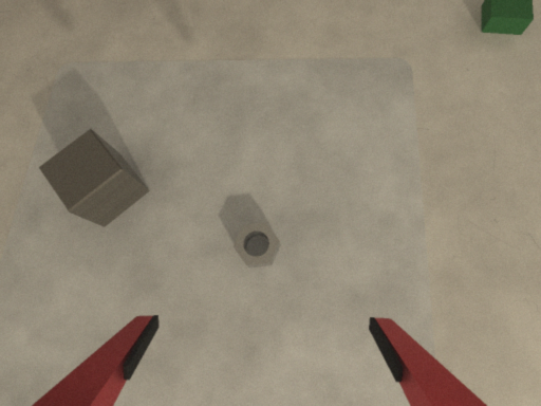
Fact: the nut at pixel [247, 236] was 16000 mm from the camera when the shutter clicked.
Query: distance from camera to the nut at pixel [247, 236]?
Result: 16000 mm can't be right. It looks like about 270 mm.
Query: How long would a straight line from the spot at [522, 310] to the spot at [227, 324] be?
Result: 221 mm
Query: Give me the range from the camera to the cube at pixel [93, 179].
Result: 256 mm
